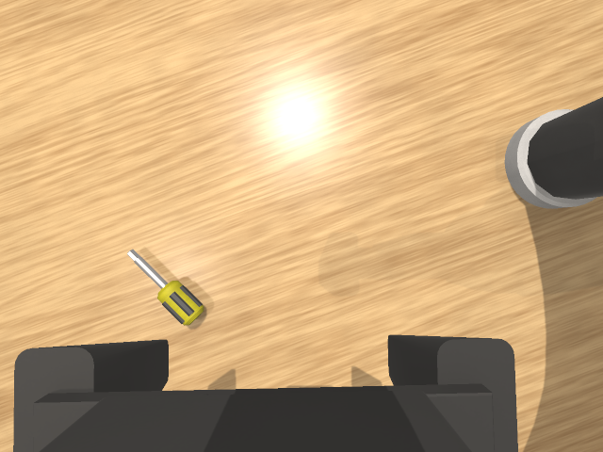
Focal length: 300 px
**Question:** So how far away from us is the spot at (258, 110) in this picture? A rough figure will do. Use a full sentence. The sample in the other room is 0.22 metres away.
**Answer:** Measured from the camera, the spot at (258, 110) is 0.3 metres away.

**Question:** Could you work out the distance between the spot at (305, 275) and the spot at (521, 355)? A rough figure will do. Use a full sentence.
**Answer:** In the real scene, the spot at (305, 275) and the spot at (521, 355) are separated by 0.22 metres, point to point.

